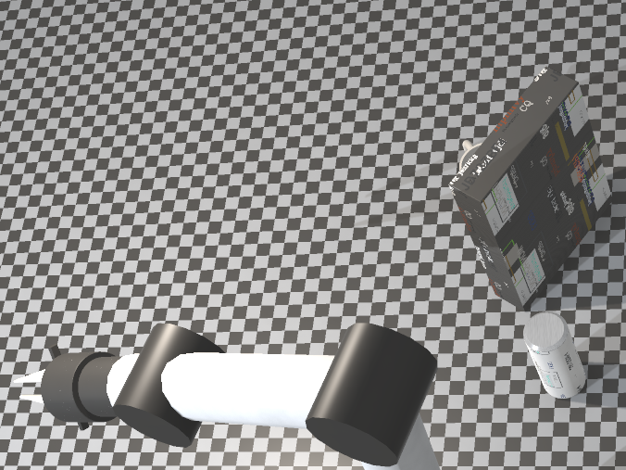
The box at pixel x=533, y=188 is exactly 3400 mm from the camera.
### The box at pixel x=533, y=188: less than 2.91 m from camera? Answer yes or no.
no

